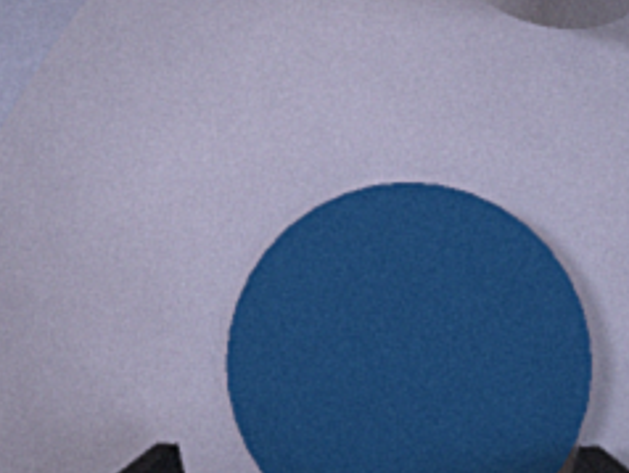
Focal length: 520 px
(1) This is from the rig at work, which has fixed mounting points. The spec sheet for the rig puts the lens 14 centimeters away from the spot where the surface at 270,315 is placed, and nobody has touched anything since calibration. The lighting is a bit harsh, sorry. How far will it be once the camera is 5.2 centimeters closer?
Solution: 8.8 centimeters
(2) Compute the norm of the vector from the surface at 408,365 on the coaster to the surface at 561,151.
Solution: 7 centimeters
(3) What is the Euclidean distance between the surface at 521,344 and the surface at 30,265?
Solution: 16.7 centimeters
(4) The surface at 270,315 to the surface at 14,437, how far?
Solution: 11.9 centimeters
